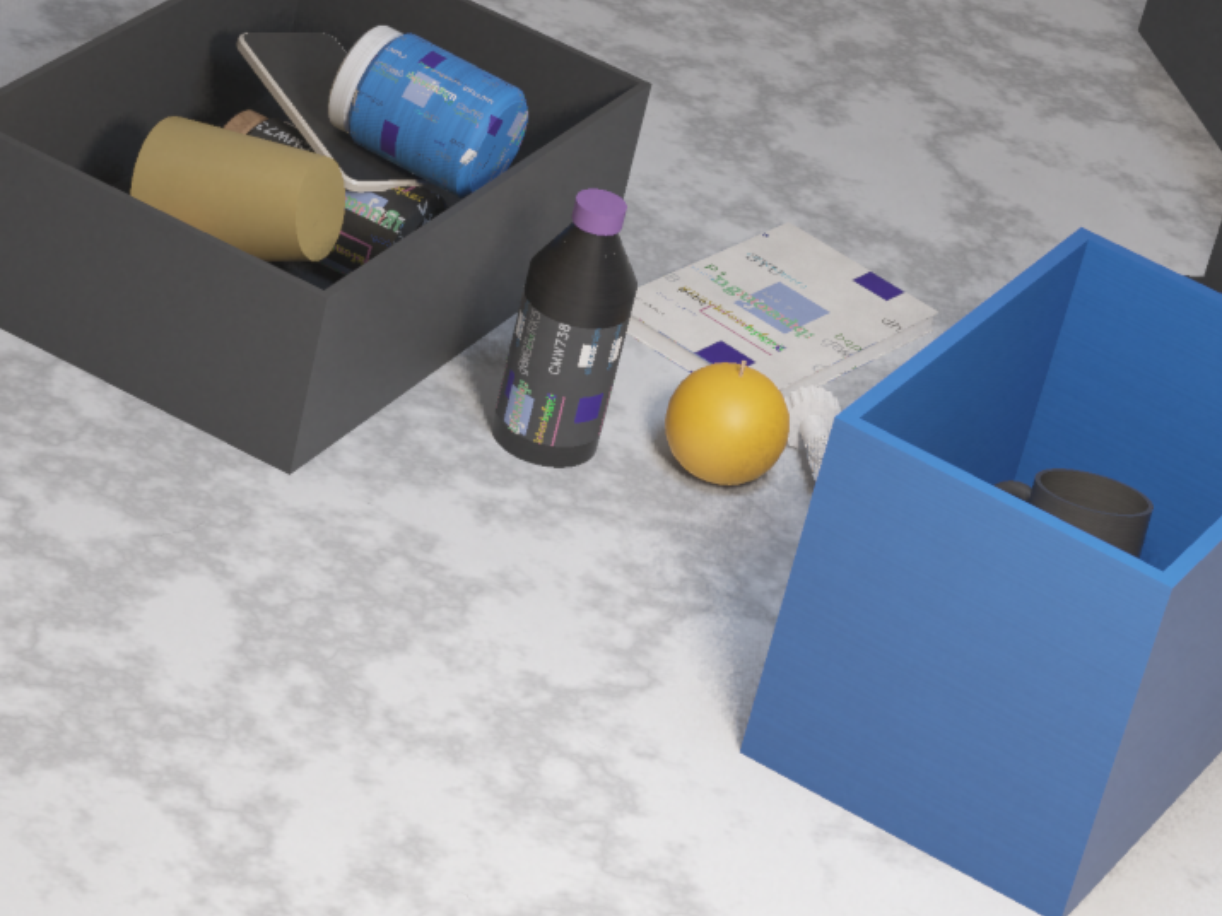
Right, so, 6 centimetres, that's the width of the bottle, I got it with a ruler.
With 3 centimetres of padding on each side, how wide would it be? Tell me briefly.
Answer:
Going by the figure you gave, it's 12 centimetres.
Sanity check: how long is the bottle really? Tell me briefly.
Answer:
16 centimetres end to end.
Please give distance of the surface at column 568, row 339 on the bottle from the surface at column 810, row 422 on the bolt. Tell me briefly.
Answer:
It comes to 18 centimetres.
